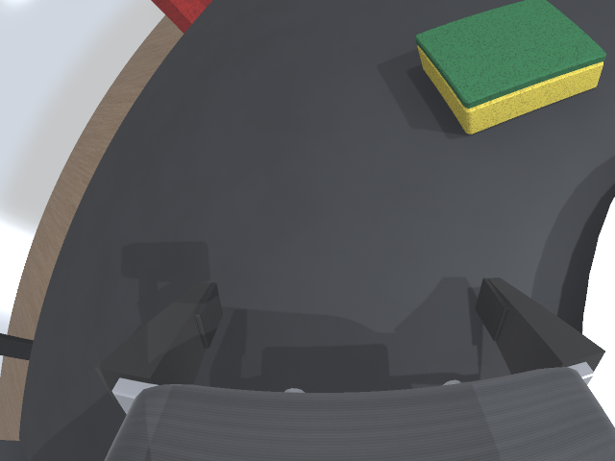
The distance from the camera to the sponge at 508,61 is 12.8cm.
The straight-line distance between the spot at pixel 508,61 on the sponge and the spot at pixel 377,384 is 17.3cm.
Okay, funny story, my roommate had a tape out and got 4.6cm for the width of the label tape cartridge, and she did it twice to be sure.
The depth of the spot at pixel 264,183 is 20.8cm.
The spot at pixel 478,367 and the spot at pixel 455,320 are 2.4cm apart.
